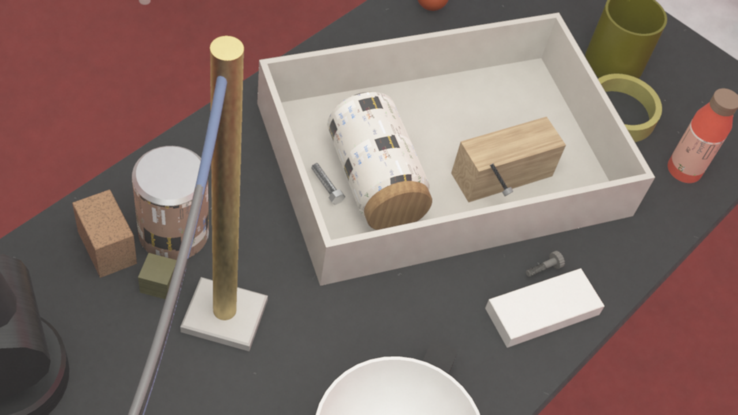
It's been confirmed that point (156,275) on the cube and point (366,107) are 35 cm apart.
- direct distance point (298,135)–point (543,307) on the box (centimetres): 42
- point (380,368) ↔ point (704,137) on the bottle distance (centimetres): 56
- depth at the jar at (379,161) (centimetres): 132
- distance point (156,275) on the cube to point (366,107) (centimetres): 35
